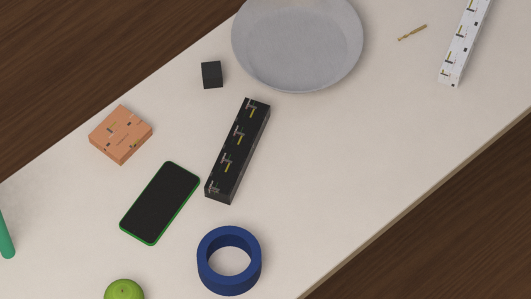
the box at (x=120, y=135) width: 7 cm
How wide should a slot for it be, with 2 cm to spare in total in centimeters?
9 cm
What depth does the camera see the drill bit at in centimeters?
210 cm
